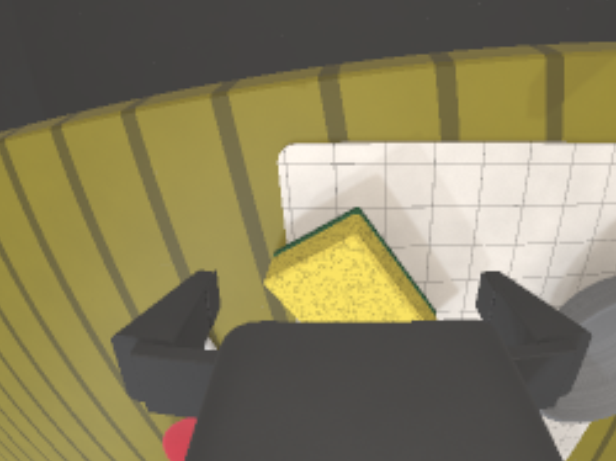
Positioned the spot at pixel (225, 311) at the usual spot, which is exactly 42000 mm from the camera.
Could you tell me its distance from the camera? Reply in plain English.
It looks closer to 295 mm, so I'd double-check that 42000 mm.
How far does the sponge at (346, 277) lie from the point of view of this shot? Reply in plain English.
Close to 224 mm.
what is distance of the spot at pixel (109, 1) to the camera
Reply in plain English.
I'd say 846 mm.
